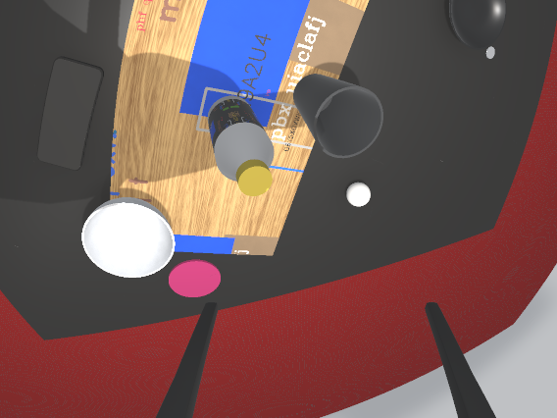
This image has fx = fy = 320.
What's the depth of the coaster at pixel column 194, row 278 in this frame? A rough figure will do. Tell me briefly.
55 cm or so.

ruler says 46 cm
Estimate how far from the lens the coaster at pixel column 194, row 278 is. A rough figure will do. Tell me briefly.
Based on your figure, 46 cm.

